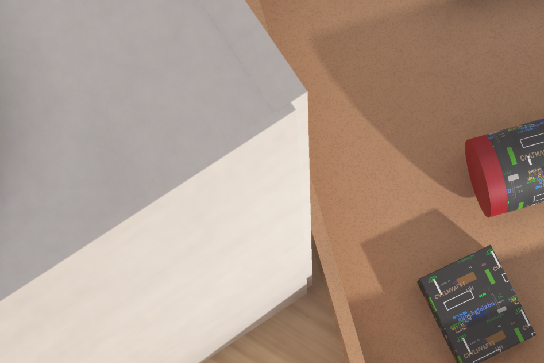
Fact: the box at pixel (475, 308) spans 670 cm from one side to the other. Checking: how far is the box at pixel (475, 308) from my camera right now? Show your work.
670 cm can't be right, so I'll go by the picture.
Real size ≈ 7.2 cm
Opposite edges: (438, 326), (513, 289)
Apparent size = √((513 − 438)² + (326 − 289)²) = 84 px
Focal length ≈ 1230 px
Depth = focal length × real size ÷ apparent size = 1230 × 7.2 ÷ 84 = 105.4 cm
